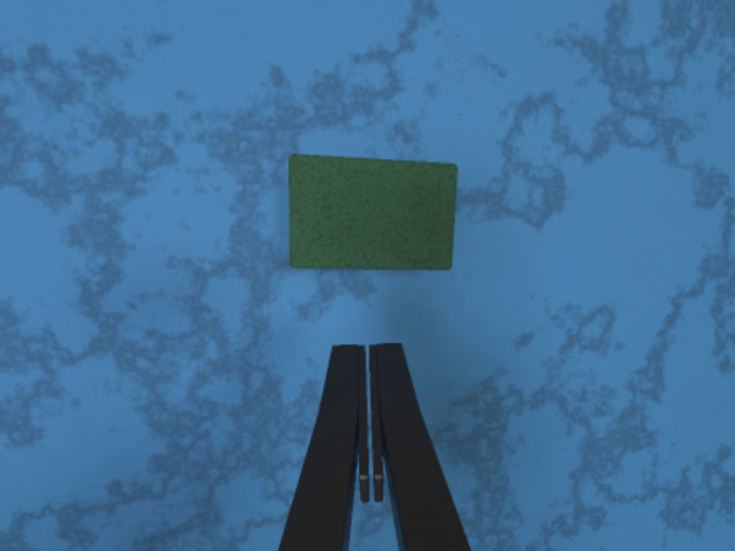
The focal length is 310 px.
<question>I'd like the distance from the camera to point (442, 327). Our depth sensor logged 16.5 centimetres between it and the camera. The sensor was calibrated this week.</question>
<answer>16.5 centimetres.</answer>
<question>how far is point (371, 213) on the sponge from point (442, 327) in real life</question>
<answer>7.5 centimetres.</answer>
